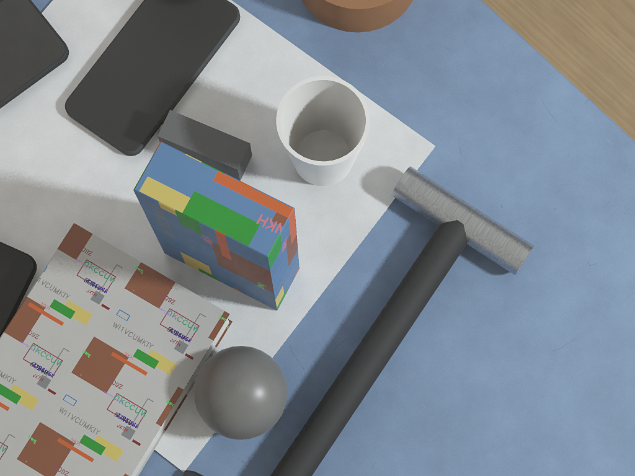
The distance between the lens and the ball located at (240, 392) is 100 centimeters.
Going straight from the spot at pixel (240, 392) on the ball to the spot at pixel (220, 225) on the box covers 15 centimeters.
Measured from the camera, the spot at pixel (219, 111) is 111 centimeters away.
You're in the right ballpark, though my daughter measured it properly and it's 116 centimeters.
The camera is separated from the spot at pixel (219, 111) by 116 centimeters.
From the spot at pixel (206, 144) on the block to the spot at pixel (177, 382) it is 19 centimeters.
